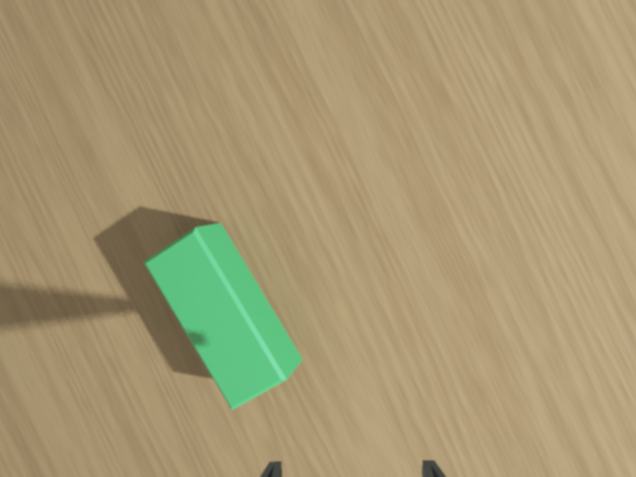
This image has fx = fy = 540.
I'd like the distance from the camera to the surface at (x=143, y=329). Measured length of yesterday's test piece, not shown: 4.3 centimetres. 27.1 centimetres
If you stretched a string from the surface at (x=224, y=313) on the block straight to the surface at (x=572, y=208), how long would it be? 15.2 centimetres
